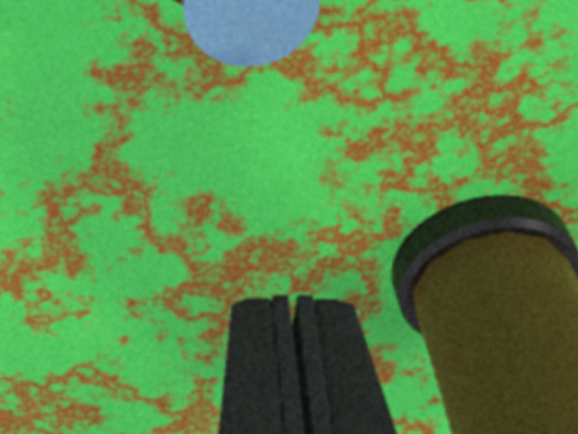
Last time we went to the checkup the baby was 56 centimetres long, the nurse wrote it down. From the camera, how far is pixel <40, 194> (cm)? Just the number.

43.8

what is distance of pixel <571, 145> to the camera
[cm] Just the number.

46

